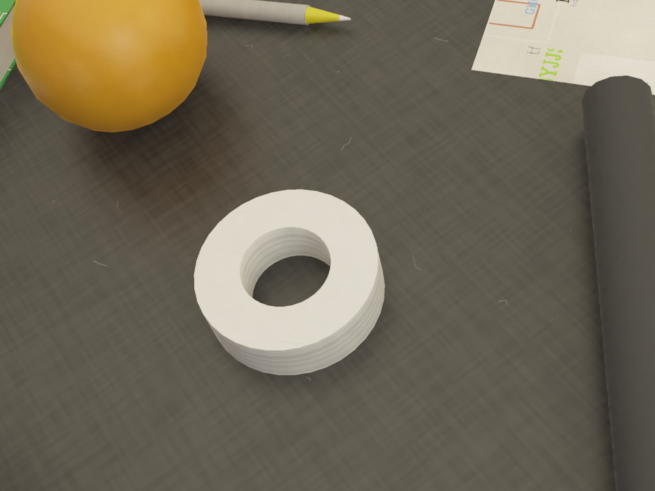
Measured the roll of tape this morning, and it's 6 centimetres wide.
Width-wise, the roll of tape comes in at 6 centimetres.
